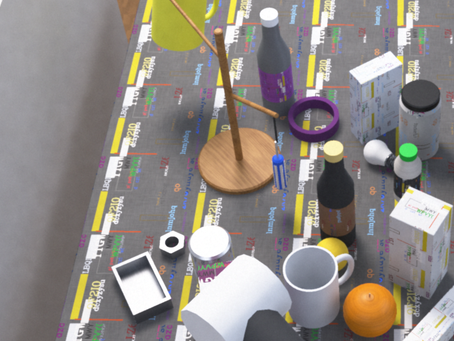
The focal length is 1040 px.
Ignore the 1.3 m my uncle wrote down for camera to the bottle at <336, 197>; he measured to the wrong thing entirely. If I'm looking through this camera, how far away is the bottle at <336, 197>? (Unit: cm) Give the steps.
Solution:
True span ≈ 5.8 cm
Edges: (317, 195), (354, 193)
Span in pixels = sqrt((354 - 317)^2 + (195 - 193)^2) = 37 px
Distance from the camera = focal length * true span / span in pixels = 1040 * 5.8 / 37 = 163.0 cm
